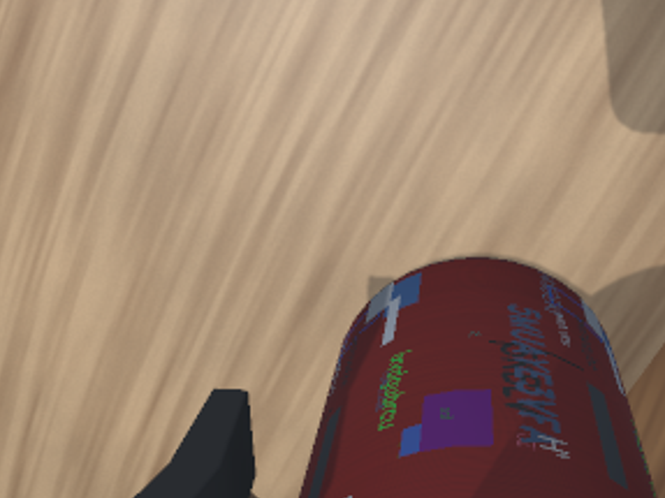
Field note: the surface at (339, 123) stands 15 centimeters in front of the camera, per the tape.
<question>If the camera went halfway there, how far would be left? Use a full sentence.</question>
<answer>It works out to 7.5 centimeters.</answer>
